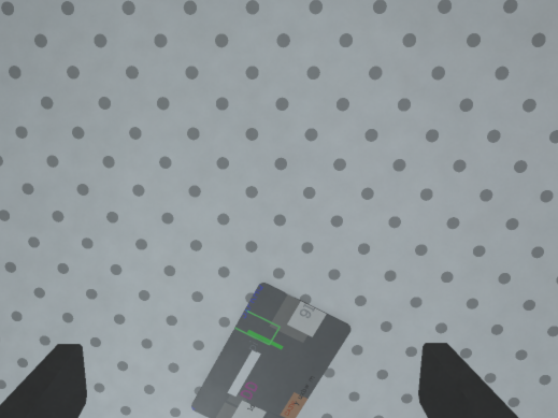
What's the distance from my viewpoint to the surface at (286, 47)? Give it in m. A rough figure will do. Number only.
0.2
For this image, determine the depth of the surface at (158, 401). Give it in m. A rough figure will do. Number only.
0.24
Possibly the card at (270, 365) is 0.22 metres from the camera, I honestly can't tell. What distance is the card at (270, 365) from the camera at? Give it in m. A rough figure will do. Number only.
0.24
